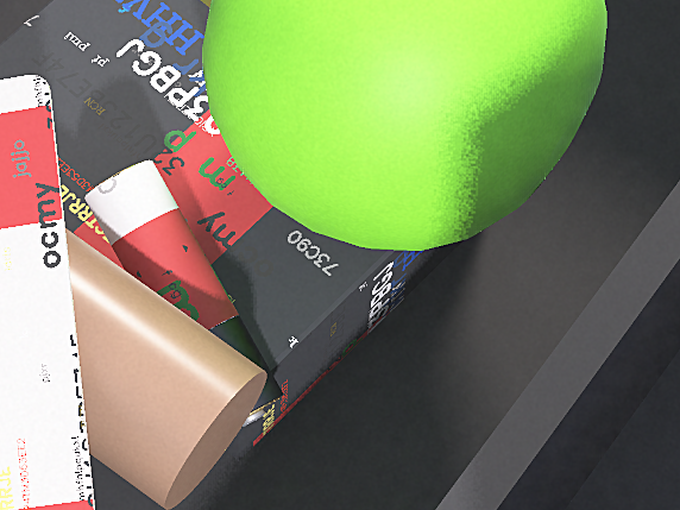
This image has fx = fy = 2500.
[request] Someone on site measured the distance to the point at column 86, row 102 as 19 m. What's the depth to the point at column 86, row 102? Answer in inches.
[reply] That 19 m doesn't fit this picture. I'd estimate 19.4 inches.
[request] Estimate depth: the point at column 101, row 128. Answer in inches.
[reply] The point at column 101, row 128 sits about 19.3 inches away.
